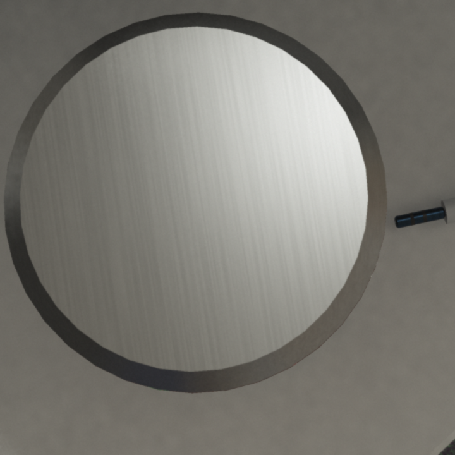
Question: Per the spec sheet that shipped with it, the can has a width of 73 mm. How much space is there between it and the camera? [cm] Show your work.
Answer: Actual span = 7.3 cm (from the question)
Edge pixels: (60, 337), (330, 67)
Span in the image = sqrt((330 - 60)^2 + (337 - 67)^2) = 382 px
Focal length: about 1200 px
Distance from the camera = focal length * actual span / span in the image = 1200 * 7.3 / 382 = 22.9 cm
